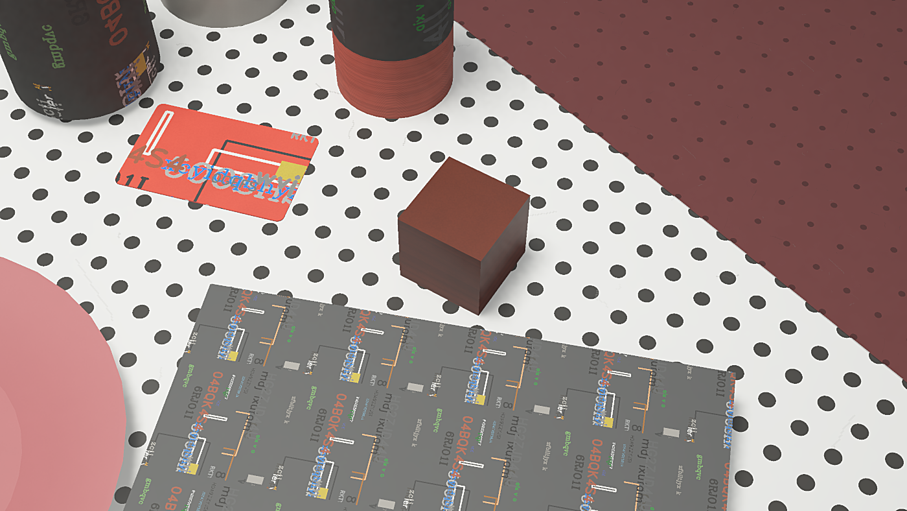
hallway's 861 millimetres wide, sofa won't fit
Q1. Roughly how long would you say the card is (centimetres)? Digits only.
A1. 8.6

